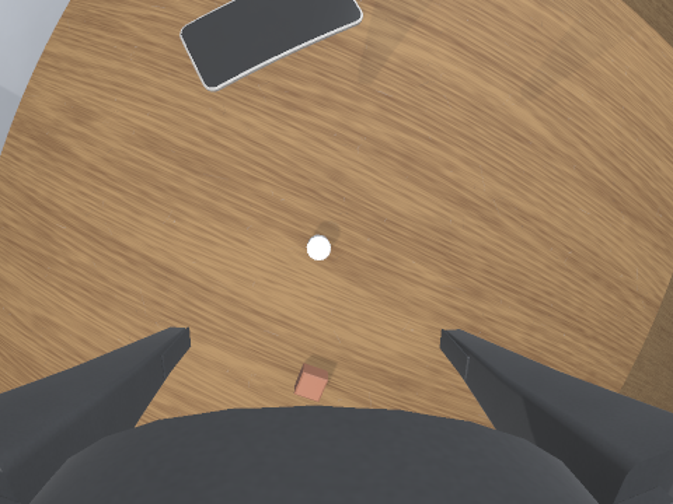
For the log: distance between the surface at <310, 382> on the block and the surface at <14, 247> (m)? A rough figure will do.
0.34 m

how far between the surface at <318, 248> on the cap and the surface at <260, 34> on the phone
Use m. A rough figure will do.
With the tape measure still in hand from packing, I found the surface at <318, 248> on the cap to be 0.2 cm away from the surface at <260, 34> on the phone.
Roughly 0.2 m. The 0.2 cm figure must have the wrong number or unit.

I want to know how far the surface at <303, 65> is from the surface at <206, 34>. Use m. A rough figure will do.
0.09 m

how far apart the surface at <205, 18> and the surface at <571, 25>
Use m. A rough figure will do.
0.38 m

